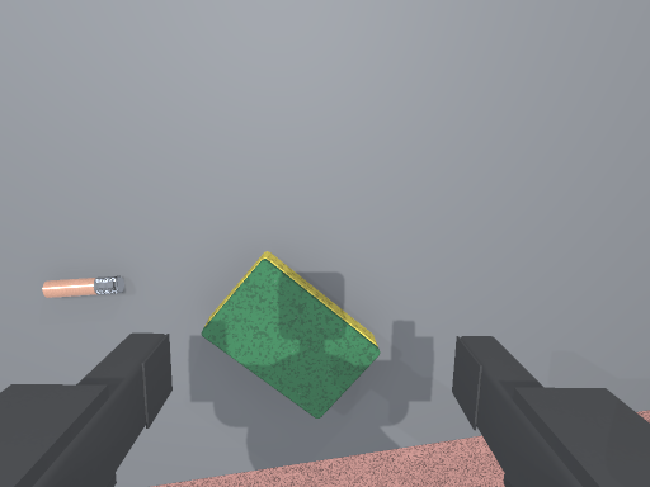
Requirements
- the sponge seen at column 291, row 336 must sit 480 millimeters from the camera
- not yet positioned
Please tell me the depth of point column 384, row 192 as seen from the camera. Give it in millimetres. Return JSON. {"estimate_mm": 263}
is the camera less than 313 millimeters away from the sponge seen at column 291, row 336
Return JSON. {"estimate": true}
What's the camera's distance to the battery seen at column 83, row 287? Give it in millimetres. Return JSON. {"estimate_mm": 255}
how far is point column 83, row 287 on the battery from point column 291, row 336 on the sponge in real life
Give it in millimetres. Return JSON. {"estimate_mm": 128}
